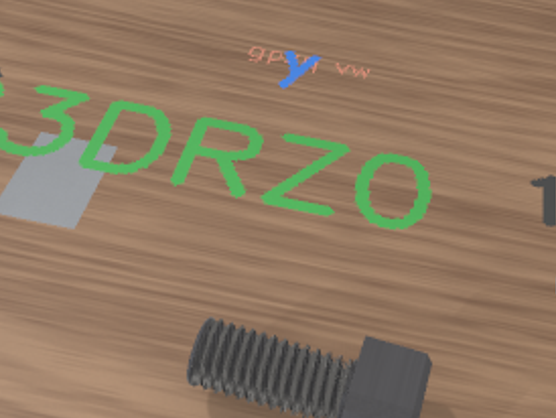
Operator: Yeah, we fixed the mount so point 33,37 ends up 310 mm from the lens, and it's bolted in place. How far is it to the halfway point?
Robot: 155 mm.
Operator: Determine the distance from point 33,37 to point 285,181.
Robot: About 103 mm.
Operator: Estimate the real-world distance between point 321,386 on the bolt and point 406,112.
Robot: About 118 mm.
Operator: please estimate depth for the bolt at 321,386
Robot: About 206 mm.
